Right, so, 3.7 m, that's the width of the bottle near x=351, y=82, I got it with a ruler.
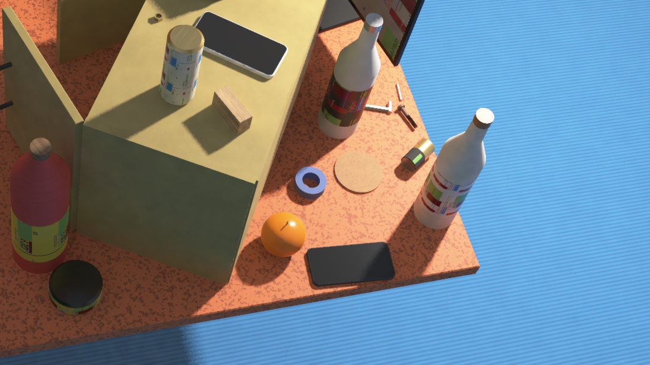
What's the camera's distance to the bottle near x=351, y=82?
2.02 m

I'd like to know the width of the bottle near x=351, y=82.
That 3.7 m doesn't fit this picture. I'd estimate 0.07 m.

